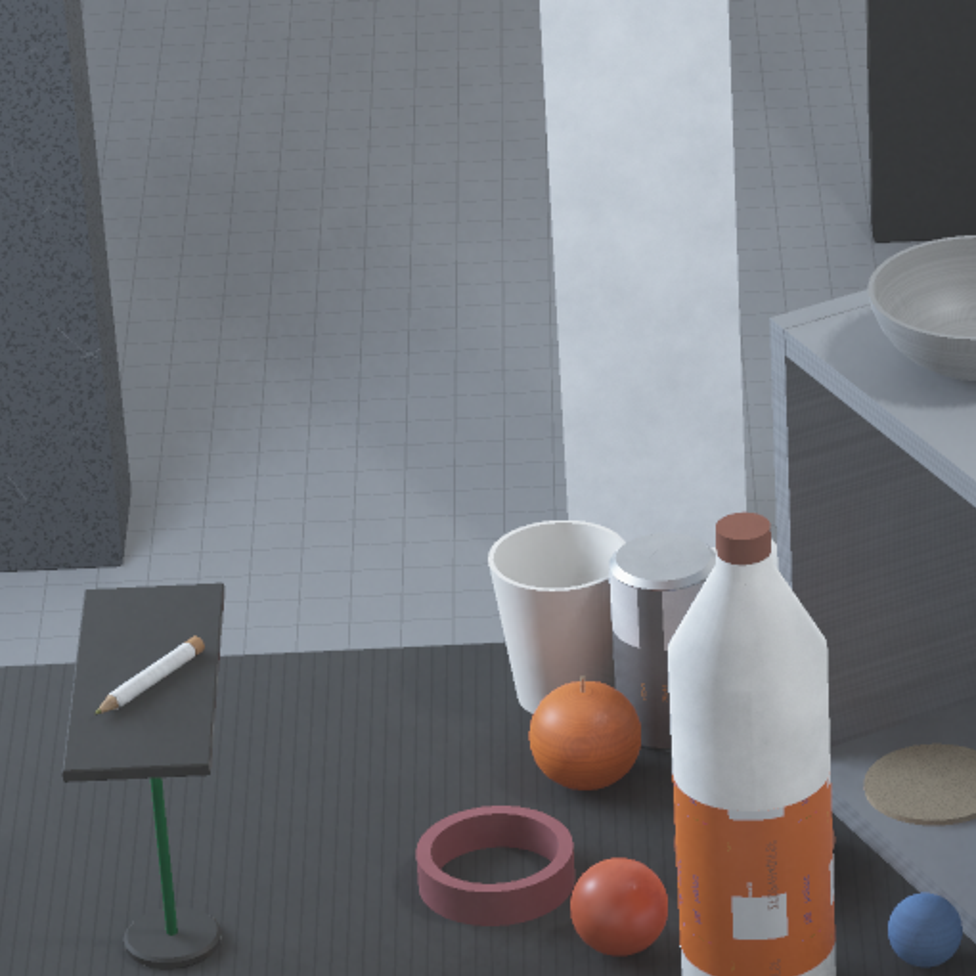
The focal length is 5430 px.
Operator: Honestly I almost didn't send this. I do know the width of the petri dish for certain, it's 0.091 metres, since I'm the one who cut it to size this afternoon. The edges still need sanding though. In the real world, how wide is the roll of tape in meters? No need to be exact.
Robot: roughly 0.1 metres
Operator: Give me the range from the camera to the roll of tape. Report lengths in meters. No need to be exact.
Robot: roughly 3.2 metres
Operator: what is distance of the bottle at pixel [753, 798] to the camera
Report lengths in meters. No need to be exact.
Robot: roughly 3 metres
